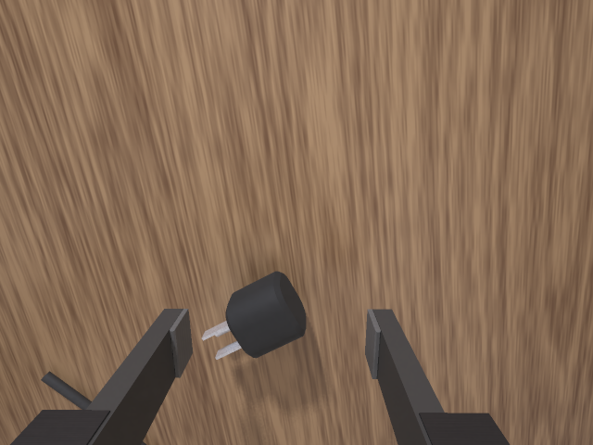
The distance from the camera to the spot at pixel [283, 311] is 15 cm.
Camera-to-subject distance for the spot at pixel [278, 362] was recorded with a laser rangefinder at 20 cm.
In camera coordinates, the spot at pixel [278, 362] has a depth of 20 cm.
